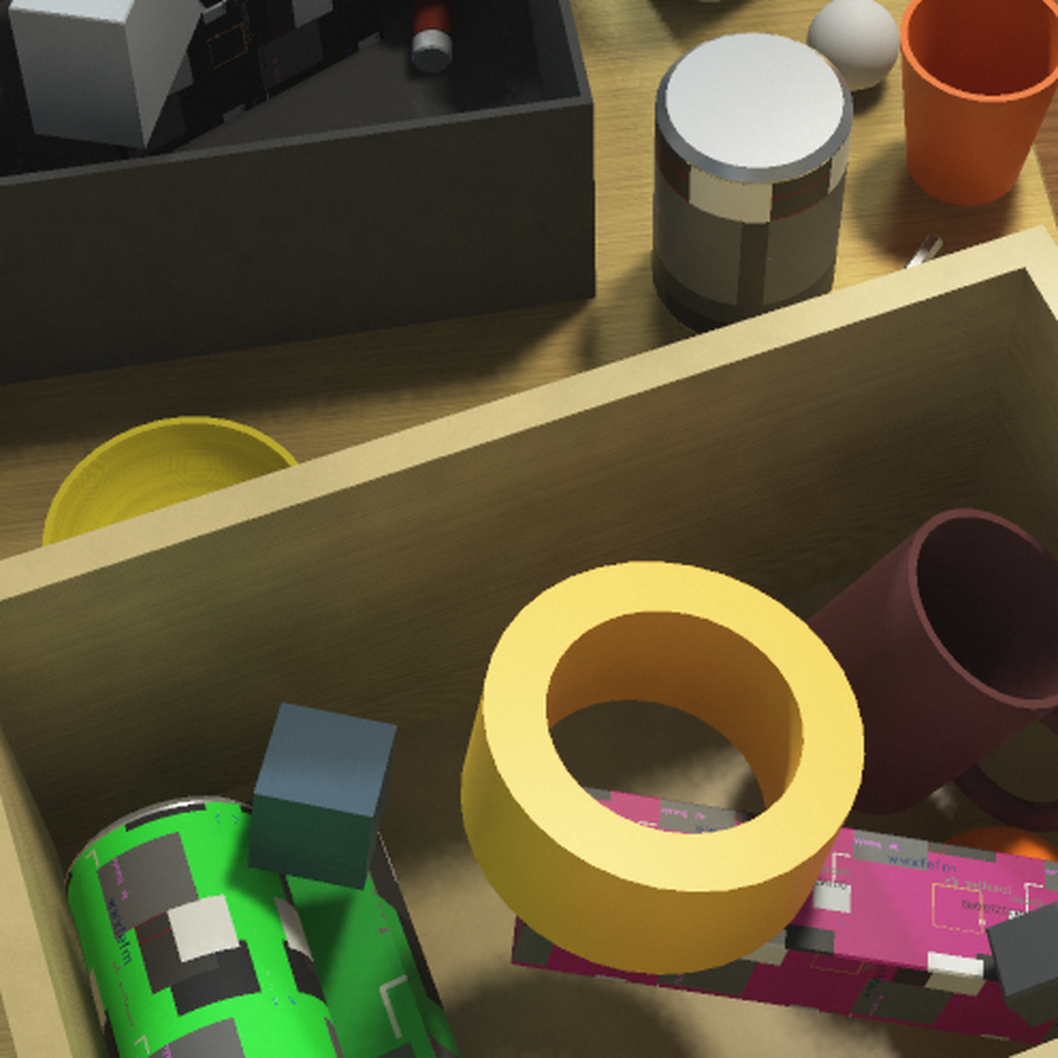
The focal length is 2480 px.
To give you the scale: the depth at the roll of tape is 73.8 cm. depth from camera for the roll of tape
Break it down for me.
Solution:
Distance from the camera ≈ 73.8 cm (given)
Answer: 73.8 cm
